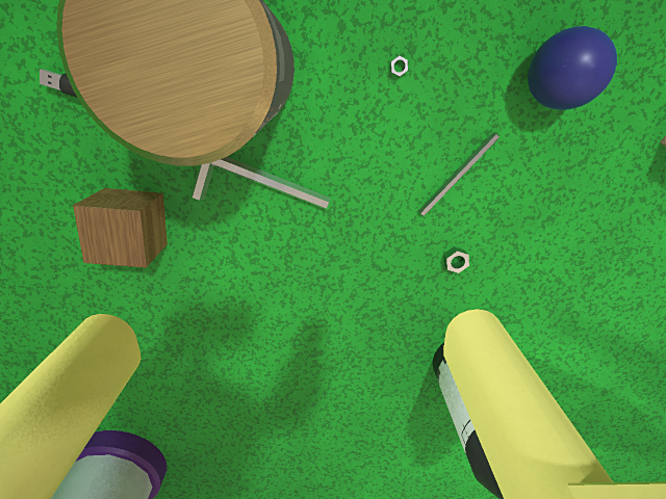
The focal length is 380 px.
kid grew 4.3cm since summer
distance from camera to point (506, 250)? 28.7cm
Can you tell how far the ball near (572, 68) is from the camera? 19.8cm
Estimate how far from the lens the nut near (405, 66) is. 22.7cm
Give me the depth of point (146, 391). 33.4cm
